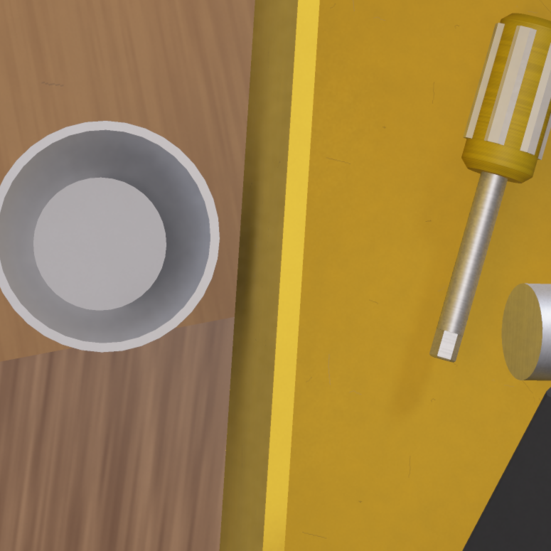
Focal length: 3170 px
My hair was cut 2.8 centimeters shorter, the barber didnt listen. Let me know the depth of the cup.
About 114.5 centimeters

